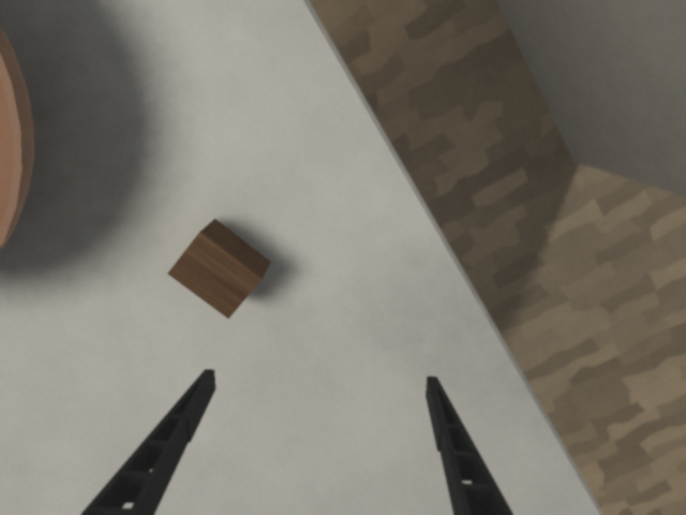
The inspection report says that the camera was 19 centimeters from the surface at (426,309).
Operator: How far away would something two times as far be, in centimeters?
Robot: 38 centimeters
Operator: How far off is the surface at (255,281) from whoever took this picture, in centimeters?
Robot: 16.9 centimeters
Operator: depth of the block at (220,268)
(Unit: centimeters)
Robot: 16.7 centimeters
